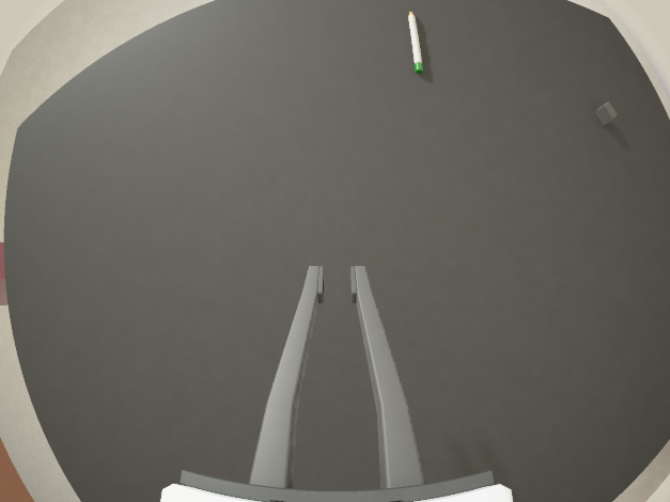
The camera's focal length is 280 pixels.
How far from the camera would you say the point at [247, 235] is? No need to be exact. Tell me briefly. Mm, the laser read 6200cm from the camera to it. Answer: It looks closer to 24cm, so I'd double-check that 6200cm.
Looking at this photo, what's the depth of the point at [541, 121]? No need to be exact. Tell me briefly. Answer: The depth is 25cm.
